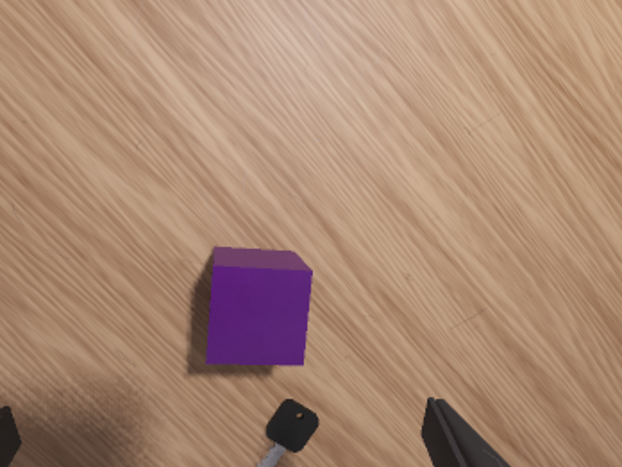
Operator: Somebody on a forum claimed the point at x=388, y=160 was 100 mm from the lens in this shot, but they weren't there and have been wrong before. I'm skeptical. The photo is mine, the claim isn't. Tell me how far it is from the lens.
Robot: 211 mm
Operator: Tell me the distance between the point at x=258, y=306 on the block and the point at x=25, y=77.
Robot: 145 mm
